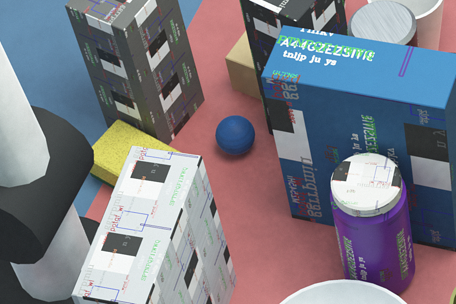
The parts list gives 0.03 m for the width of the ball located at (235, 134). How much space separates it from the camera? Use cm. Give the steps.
True size ≈ 3.0 cm (given)
Endpoints: (219, 124), (251, 146)
Size in the image = sqrt((251 - 219)^2 + (146 - 124)^2) = 39 px
Focal length ≈ 1600 px
Distance = focal length * true size / size in the image = 1600 * 3.0 / 39 = 123.1 cm
